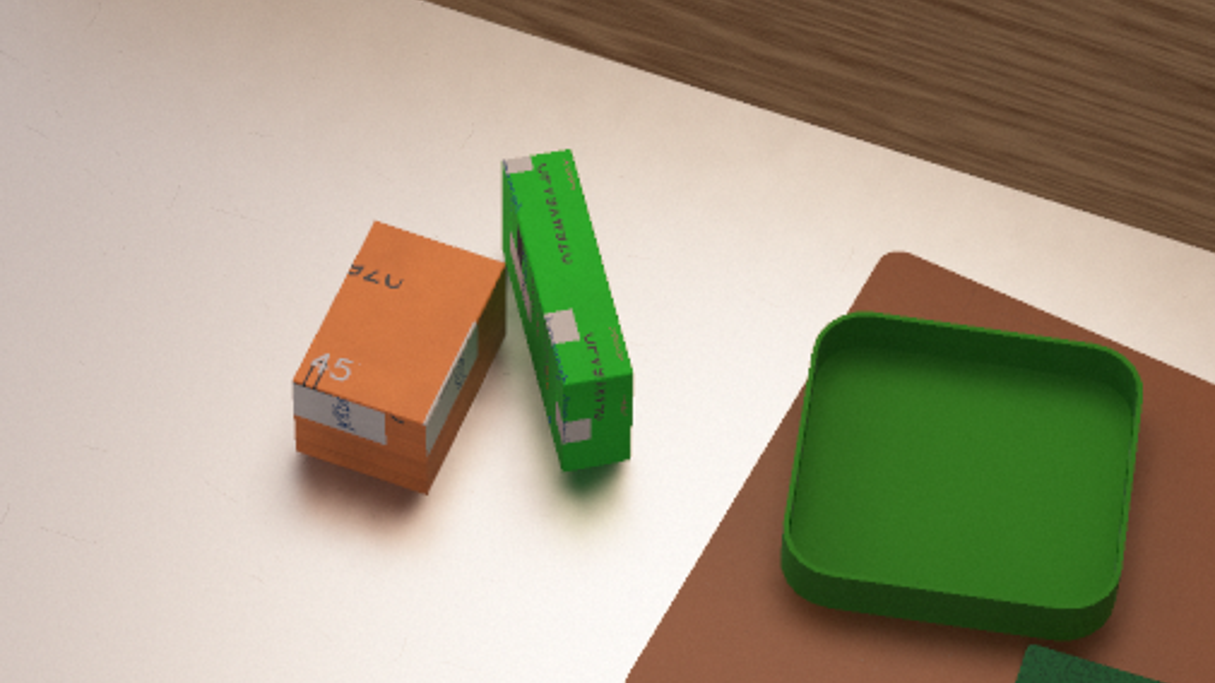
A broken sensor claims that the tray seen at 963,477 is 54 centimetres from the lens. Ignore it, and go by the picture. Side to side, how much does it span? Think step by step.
Depth ~ 283.0 cm
Edges: (796, 452), (1129, 499)
Apparent size = sqrt((1129 - 796)**2 + (499 - 452)**2) = 336 px
Focal length ~ 5100 px
Actual size = depth * apparent size / focal length = 283.0 * 336 / 5100 = 18.6 cm
